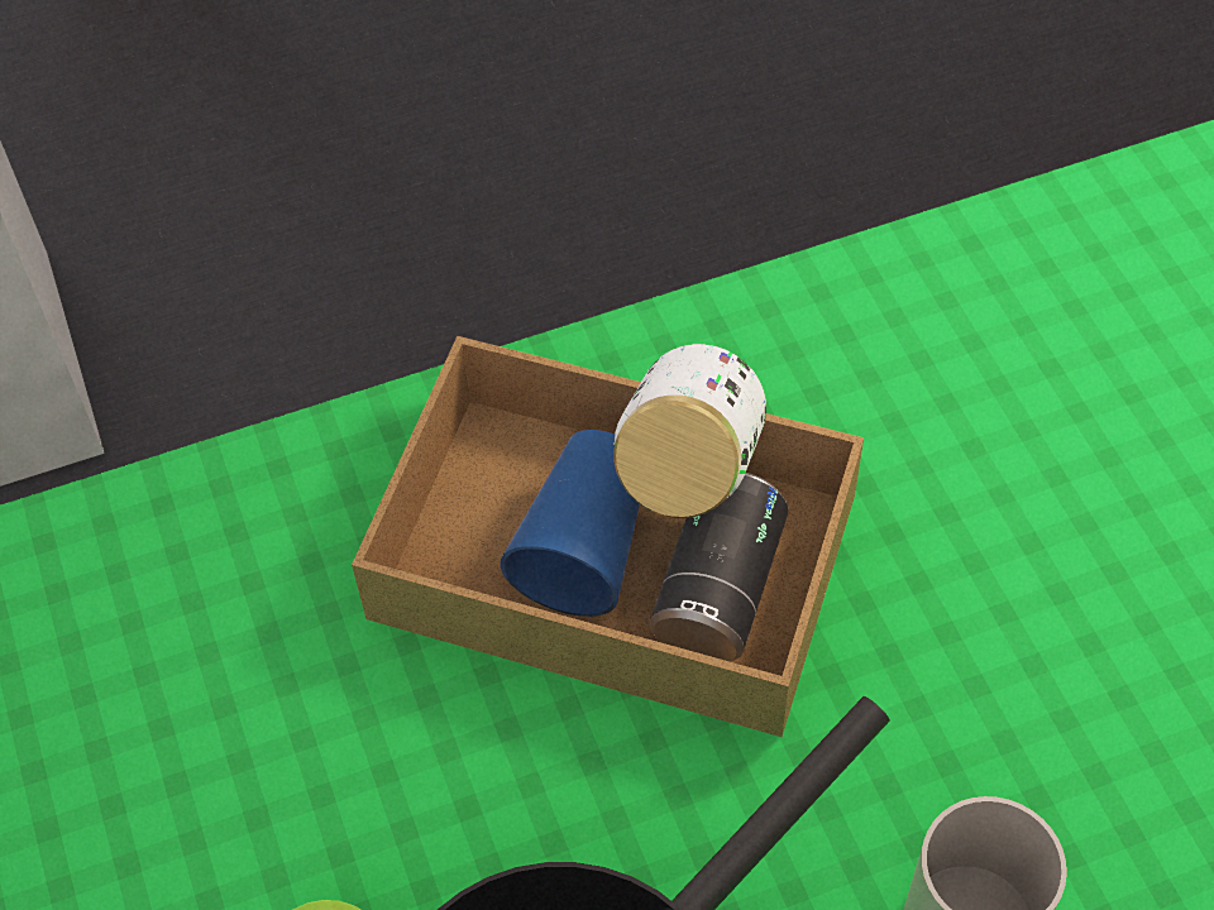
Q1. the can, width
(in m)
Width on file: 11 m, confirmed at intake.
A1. That 11 m doesn't fit this picture. I'd estimate 0.06 m.

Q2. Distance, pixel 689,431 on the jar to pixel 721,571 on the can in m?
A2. 0.11 m

